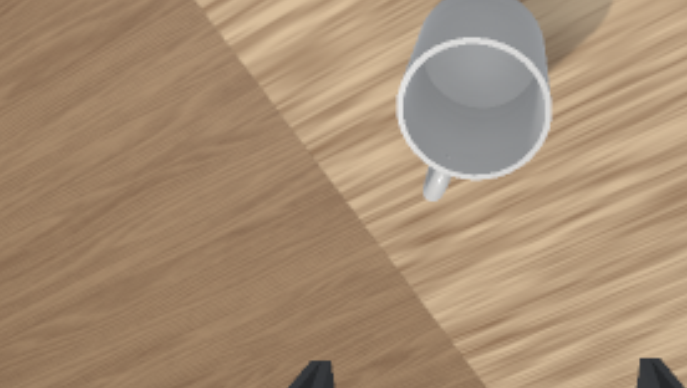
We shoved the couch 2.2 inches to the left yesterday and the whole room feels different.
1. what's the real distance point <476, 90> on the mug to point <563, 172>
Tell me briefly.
About 3.2 inches, straight-line.
